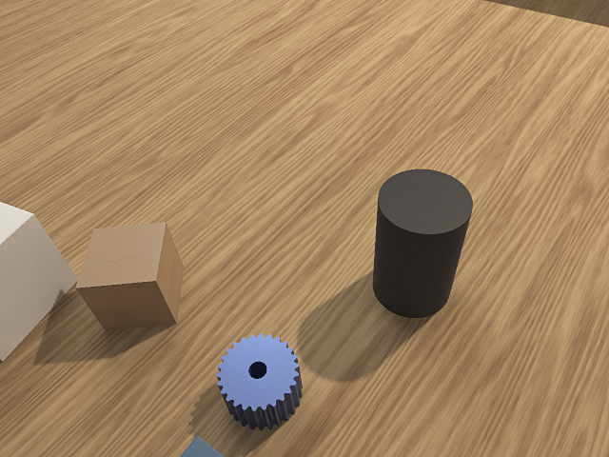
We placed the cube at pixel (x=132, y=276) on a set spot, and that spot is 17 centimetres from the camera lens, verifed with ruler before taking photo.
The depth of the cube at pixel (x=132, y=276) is 17 centimetres.
